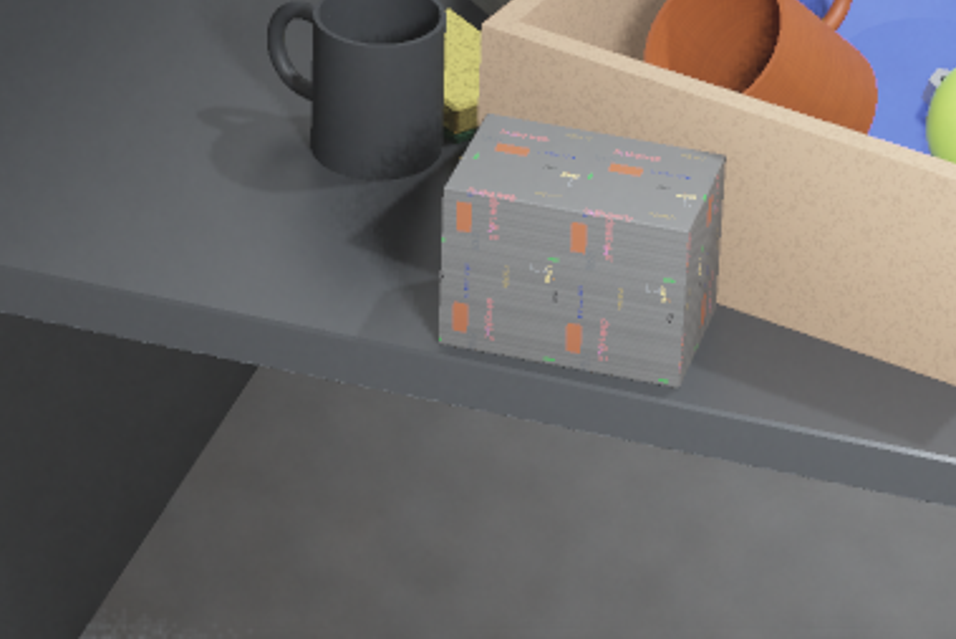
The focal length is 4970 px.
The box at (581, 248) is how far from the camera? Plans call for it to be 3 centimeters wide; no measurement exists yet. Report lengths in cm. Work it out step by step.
Physical size ≈ 14.3 cm
Edges: (443, 225), (716, 274)
Size in pixels = sqrt((716 - 443)^2 + (274 - 225)^2) = 277 px
Distance = focal length * physical size / size in pixels = 4970 * 14.3 / 277 = 256.6 cm
